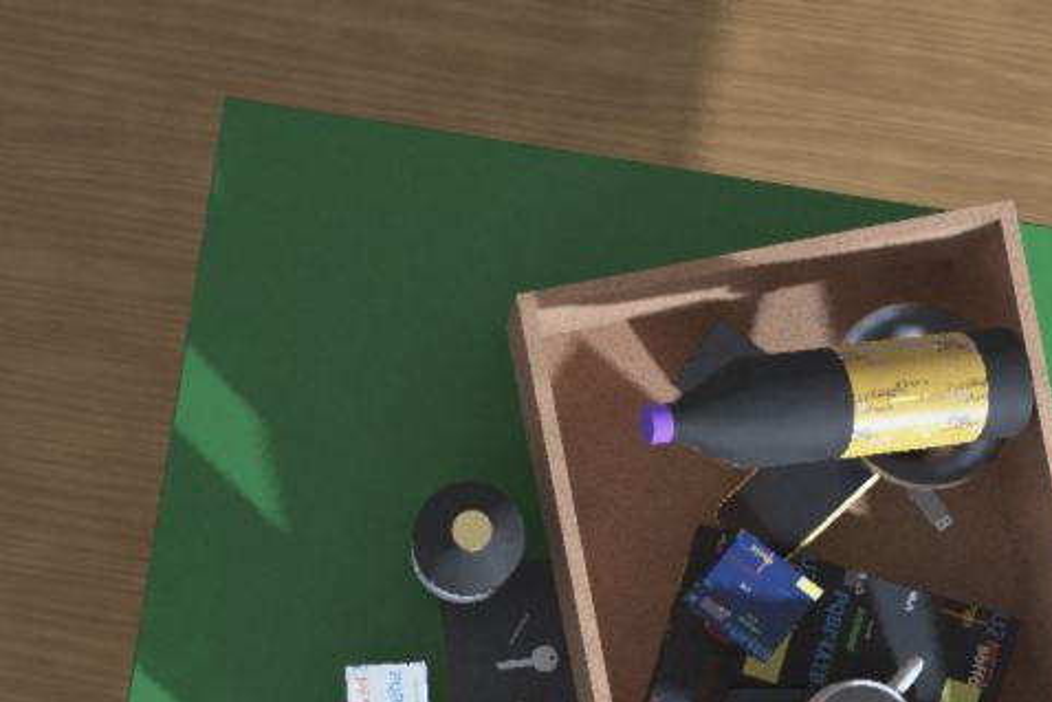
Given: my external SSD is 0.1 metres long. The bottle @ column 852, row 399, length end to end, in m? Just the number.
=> 0.32
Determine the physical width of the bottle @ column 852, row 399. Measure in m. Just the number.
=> 0.09
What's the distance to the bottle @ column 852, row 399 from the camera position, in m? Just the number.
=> 2.64
